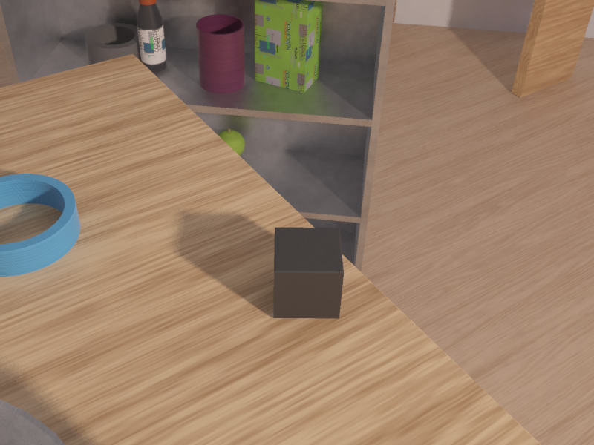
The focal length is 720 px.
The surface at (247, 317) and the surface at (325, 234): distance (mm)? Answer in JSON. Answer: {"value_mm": 78}
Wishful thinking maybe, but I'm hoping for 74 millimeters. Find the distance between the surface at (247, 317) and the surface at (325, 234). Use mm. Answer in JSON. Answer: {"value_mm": 78}
